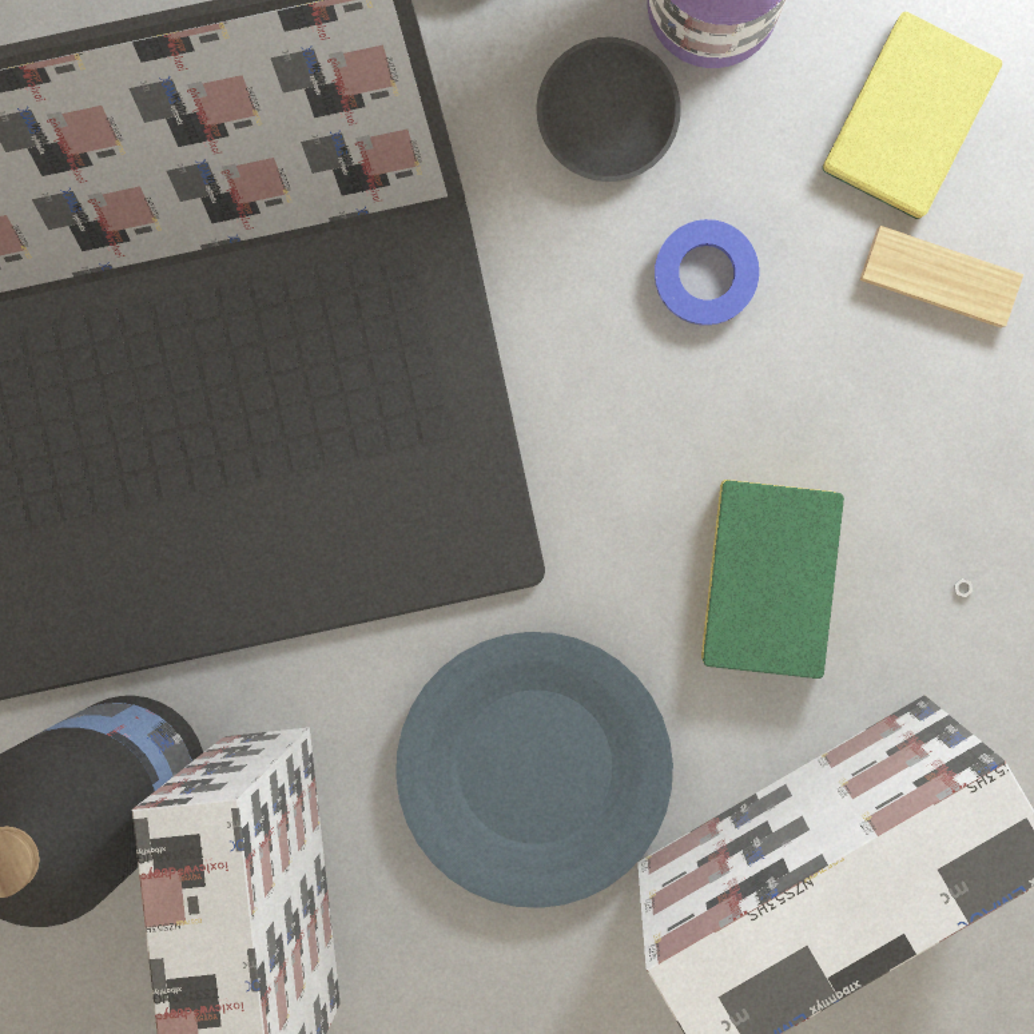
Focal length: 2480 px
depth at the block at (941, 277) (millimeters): 1405
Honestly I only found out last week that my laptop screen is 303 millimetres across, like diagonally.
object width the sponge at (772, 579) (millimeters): 68
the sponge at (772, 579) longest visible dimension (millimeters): 105
